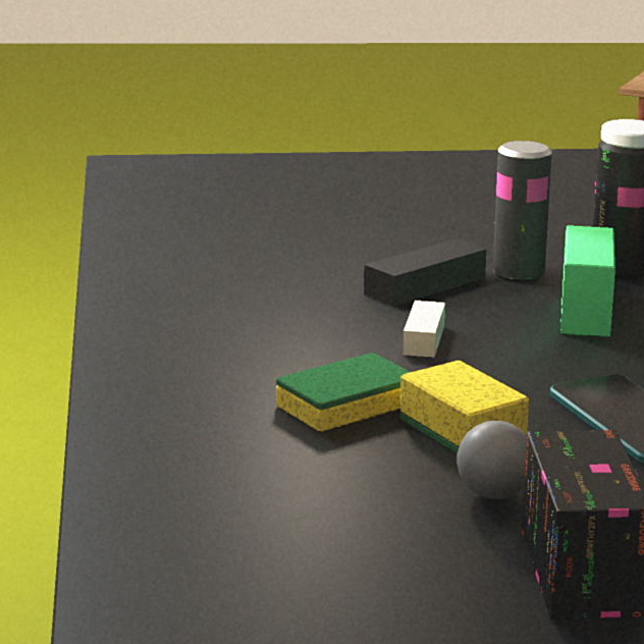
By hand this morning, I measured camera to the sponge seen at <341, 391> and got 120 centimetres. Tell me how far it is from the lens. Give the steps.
Distance from the camera: about 120.0 cm (given)
No estimate is needed, so the answer is 120.0 cm.
